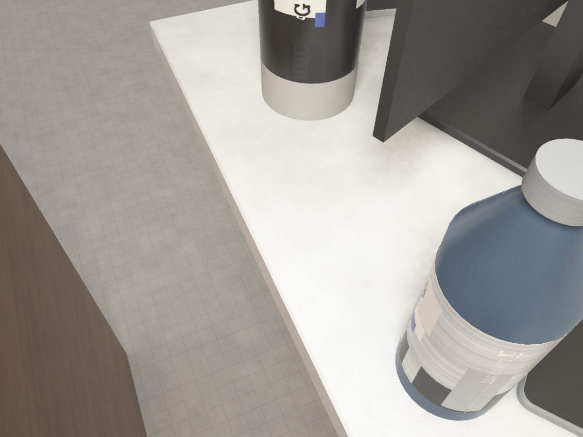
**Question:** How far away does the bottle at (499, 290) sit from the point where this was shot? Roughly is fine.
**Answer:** Around 8 inches.

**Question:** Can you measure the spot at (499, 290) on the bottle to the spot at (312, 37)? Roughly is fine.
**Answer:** Around 10 inches.

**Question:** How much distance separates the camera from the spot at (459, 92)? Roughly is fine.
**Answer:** Around 18 inches.

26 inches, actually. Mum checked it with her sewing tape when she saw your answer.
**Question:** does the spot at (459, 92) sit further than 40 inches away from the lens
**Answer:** No.

